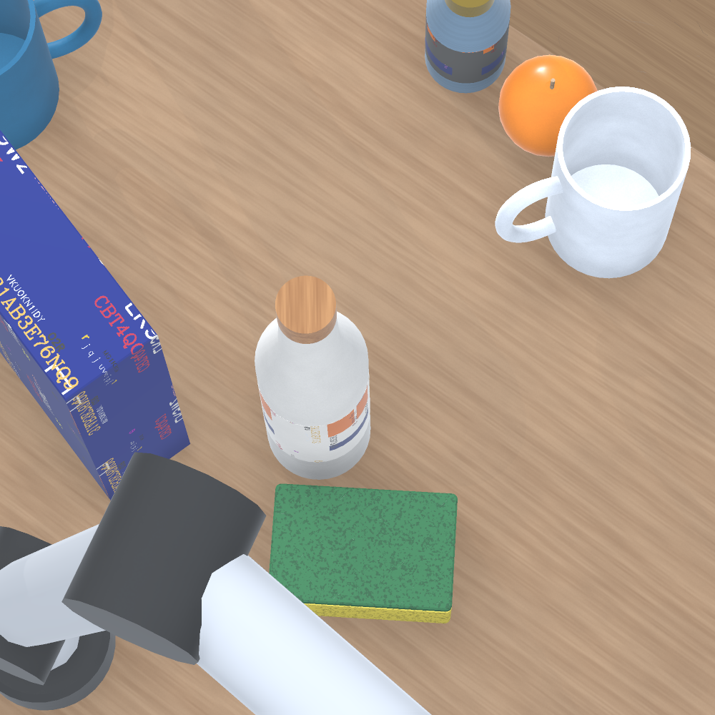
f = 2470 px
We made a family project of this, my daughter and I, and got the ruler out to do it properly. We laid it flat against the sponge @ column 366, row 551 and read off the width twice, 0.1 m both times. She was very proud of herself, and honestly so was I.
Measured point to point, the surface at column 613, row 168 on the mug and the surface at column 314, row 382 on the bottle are 0.3 m apart.
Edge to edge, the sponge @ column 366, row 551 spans 0.1 m.
